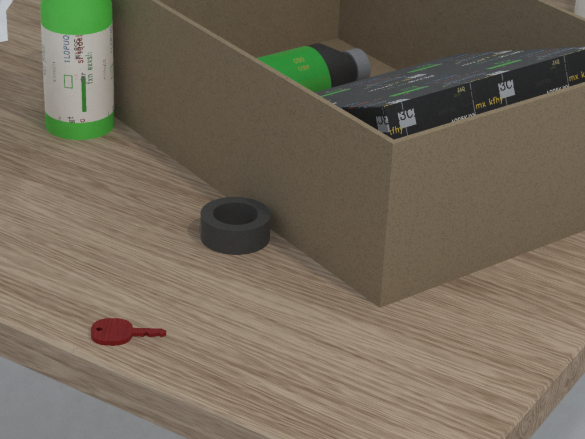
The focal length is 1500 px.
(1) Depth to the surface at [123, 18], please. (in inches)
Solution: About 45.8 inches
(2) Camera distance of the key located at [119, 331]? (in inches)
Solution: About 37 inches
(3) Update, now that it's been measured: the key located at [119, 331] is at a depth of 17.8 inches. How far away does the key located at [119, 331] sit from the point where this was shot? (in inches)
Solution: 17.8 inches
